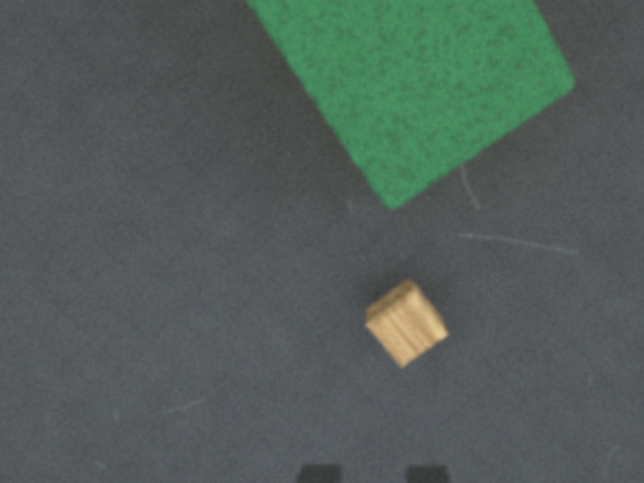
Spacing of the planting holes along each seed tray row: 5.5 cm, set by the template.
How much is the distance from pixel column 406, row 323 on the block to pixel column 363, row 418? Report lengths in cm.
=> They're about 4.7 cm apart.
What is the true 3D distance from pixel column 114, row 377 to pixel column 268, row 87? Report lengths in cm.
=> roughly 10.9 cm
